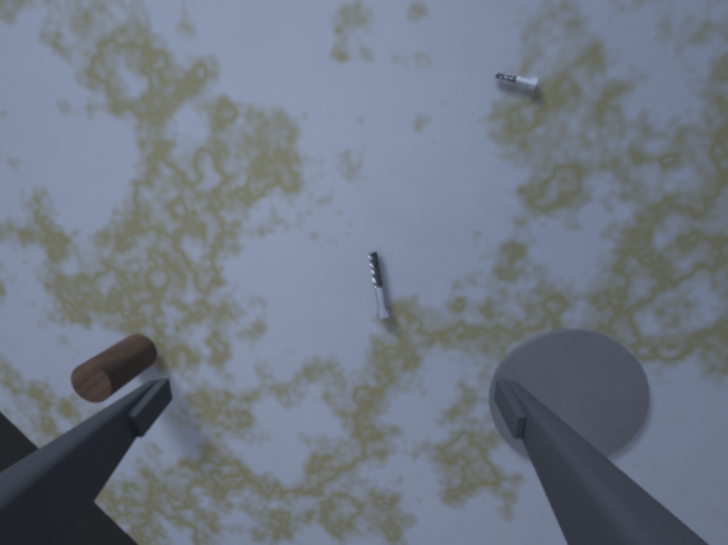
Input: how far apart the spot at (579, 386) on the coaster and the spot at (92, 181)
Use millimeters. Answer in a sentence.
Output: Measured in 3D, the distance from the spot at (579, 386) on the coaster to the spot at (92, 181) is 301 mm.
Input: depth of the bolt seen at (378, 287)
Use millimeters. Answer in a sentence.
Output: The distance from the camera to the bolt seen at (378, 287) is 216 mm.
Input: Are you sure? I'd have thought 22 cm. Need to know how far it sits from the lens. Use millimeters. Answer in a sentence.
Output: The distance from the camera to the bolt seen at (378, 287) is 216 mm.
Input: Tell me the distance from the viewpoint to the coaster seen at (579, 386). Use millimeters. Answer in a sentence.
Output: The camera sees the coaster seen at (579, 386) at a depth of 219 mm.
